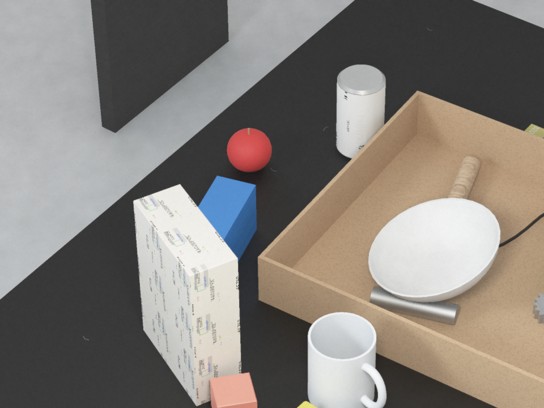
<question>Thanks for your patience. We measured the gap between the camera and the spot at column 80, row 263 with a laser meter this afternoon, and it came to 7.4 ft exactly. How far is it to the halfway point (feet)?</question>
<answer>3.7</answer>
